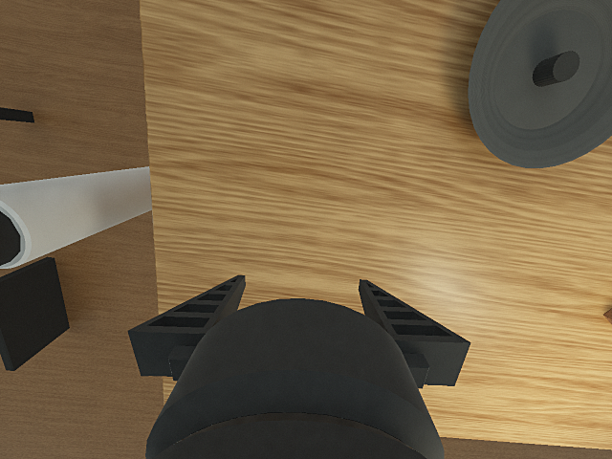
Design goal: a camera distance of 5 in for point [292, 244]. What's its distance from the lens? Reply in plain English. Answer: Point [292, 244] is at a depth of 11 in.
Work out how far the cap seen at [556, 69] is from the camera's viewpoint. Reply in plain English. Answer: The distance between the lens and the cap seen at [556, 69] is 8 in.
